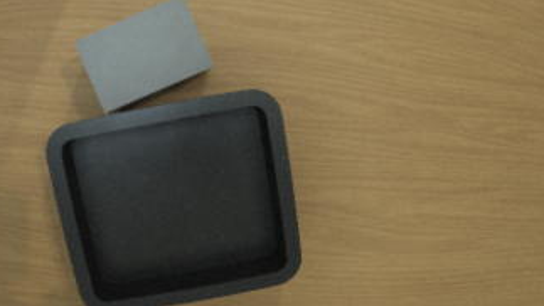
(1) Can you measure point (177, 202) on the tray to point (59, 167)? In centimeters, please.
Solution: about 6.2 centimeters
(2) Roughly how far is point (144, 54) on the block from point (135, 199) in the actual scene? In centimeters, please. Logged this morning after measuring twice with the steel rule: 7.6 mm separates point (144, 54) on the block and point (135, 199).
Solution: About 7.6 centimeters, going by the photo. Is 7.6 mm a typo?
